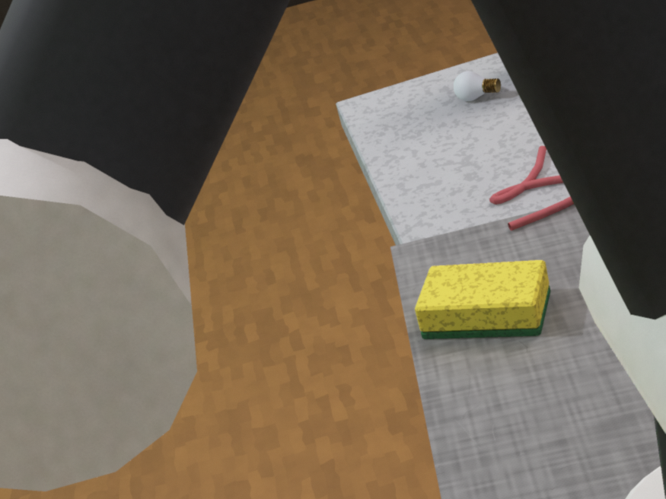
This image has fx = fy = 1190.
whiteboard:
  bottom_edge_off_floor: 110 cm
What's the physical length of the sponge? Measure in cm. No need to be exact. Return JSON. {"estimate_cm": 9}
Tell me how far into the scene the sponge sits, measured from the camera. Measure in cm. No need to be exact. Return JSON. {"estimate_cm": 82}
